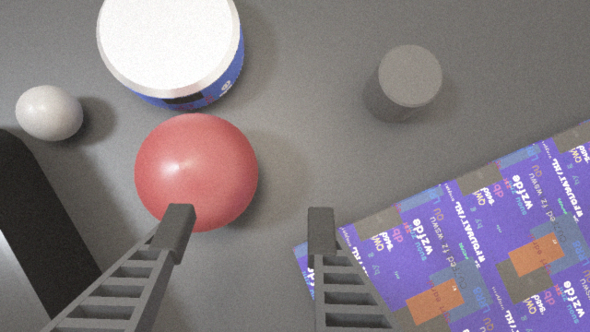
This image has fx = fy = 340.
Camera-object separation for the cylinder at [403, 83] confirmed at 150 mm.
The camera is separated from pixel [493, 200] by 169 mm.
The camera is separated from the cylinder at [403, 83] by 150 mm.
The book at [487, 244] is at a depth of 167 mm.
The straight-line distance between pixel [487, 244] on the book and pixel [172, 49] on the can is 176 mm.
